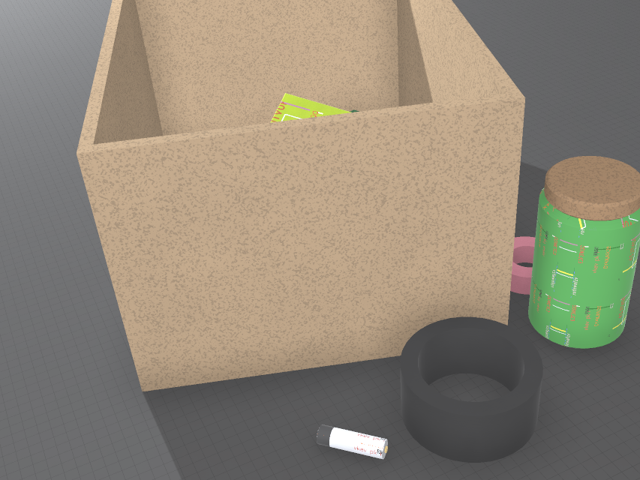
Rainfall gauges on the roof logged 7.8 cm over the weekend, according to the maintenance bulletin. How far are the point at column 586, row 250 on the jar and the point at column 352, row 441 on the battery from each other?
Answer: 22 cm
